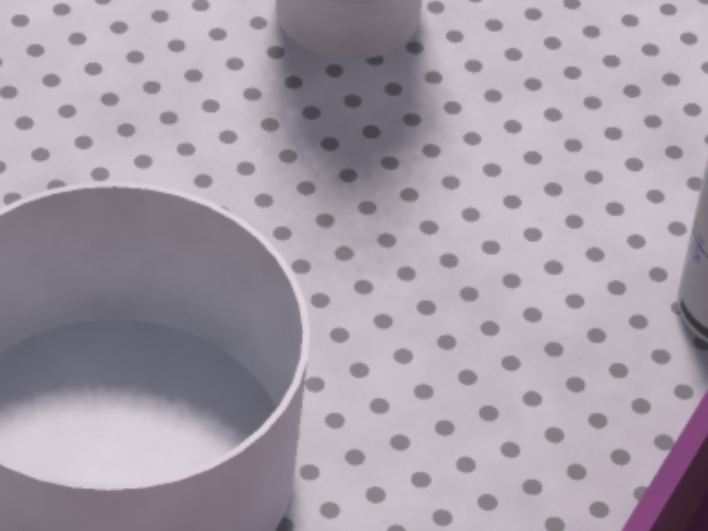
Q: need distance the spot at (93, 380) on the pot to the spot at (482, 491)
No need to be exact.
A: Around 0.2 meters.
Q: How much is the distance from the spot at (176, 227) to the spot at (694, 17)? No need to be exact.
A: About 0.4 meters.
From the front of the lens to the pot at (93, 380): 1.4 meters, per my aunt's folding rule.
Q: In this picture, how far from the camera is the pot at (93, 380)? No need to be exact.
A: Depth: 1.4 meters.
